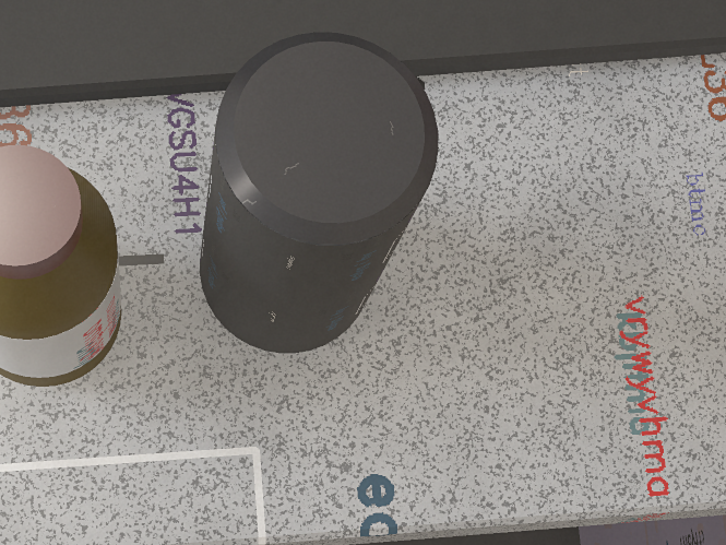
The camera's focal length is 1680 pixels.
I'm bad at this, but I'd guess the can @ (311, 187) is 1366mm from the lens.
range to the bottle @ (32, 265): 401mm
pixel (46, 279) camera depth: 416mm
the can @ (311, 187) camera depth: 390mm
